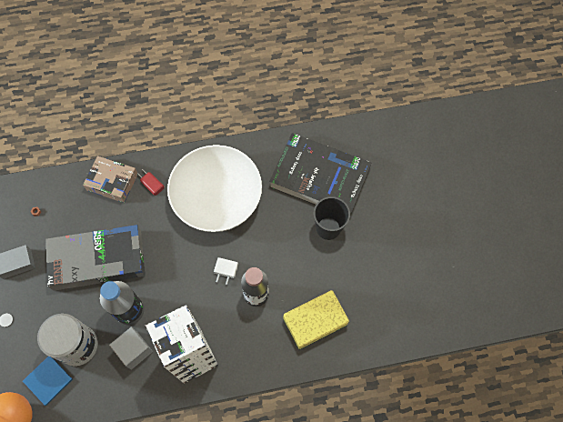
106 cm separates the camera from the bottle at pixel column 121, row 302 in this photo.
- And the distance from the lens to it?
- 106 cm.
